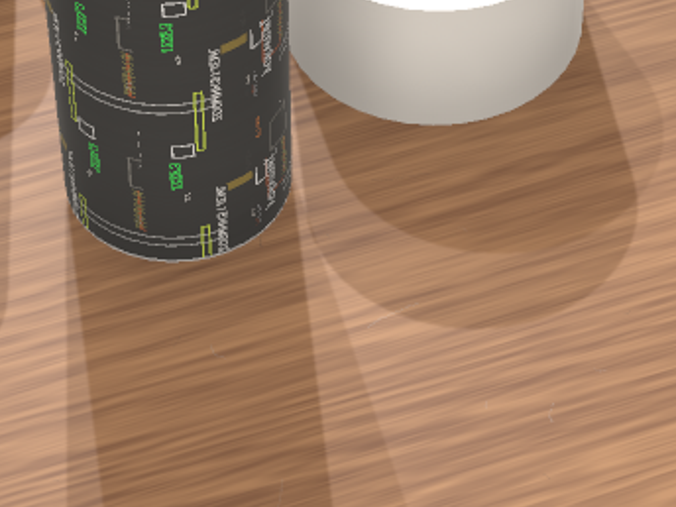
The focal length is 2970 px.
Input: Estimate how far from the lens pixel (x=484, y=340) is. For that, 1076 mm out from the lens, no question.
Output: 1076 mm
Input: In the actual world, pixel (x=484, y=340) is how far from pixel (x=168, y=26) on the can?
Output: About 172 mm
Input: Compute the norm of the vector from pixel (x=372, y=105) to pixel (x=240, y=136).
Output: About 103 mm
